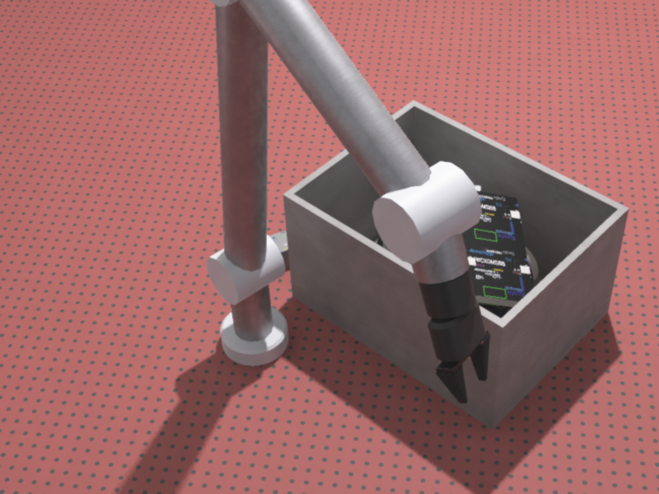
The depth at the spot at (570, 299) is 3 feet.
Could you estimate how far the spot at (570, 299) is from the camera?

3 feet.

